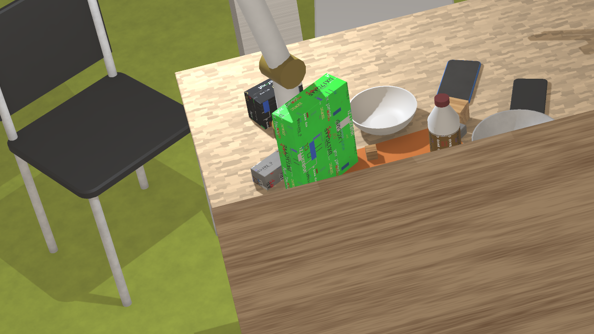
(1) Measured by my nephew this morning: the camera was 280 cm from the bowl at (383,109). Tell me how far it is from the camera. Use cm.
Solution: 280 cm
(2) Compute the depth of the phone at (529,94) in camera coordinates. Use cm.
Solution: roughly 277 cm
